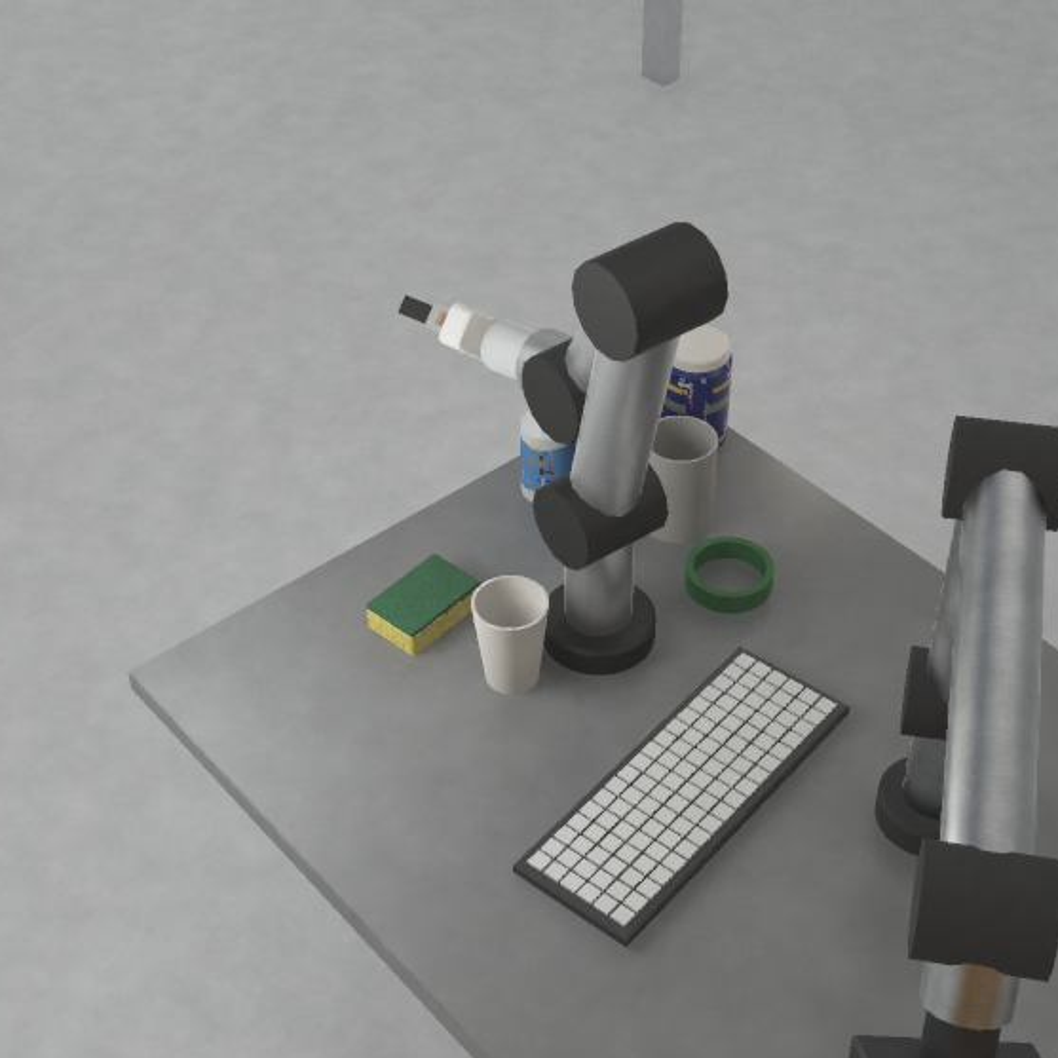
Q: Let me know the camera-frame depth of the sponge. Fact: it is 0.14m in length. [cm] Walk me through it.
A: Physical size ≈ 14.0 cm (from the question)
Edges: (382, 636), (464, 572)
Apparent size = sqrt((464 - 382)^2 + (636 - 572)^2) = 104 px
Focal length ≈ 1880 px
Depth = focal length * physical size / apparent size = 1880 * 14.0 / 104 = 253.1 cm
